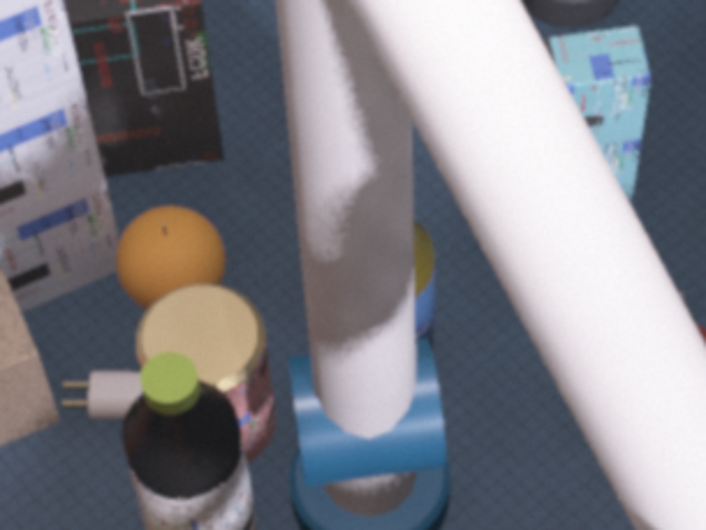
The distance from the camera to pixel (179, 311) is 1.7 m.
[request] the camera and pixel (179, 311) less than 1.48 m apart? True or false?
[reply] False
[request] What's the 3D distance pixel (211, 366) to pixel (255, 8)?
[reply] Approximately 0.49 m
